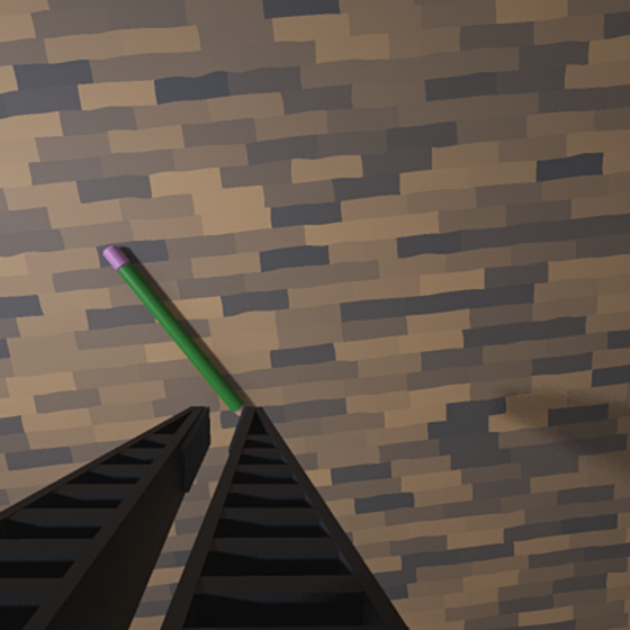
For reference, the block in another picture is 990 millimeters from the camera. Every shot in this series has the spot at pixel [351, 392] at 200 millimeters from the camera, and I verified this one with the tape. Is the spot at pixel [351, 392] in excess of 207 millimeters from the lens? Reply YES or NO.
NO.
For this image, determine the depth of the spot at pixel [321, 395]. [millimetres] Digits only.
200
